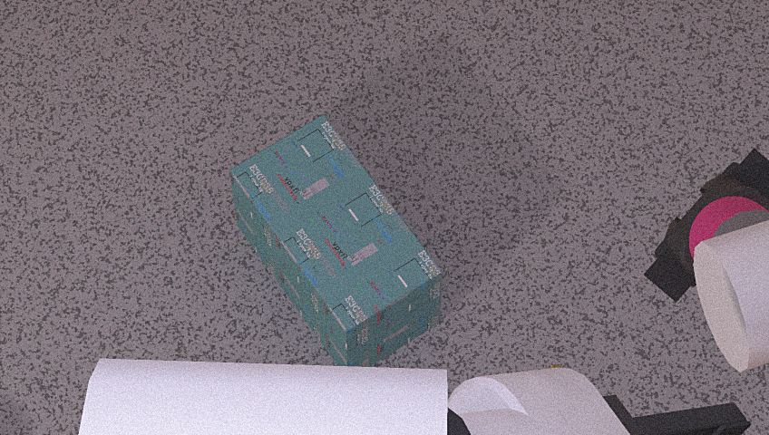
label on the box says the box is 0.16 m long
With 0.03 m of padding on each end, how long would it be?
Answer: 0.22 m
